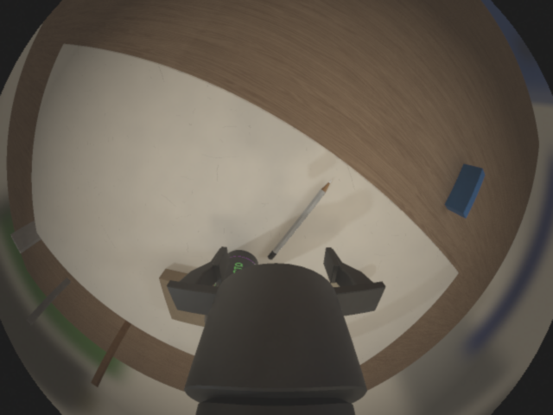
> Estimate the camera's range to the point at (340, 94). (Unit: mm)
762
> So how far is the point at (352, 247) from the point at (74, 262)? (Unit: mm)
590
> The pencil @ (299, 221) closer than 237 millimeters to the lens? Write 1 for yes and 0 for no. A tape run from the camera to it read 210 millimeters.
1
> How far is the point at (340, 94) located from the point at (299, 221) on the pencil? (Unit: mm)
834
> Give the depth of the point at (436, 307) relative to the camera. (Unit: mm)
1429
